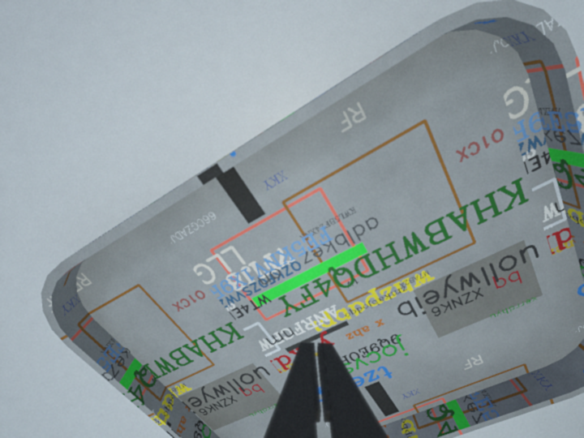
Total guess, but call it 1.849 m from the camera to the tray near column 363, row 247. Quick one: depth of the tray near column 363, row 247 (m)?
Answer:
0.174
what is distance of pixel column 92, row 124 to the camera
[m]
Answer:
0.151
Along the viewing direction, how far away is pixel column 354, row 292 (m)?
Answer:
0.186
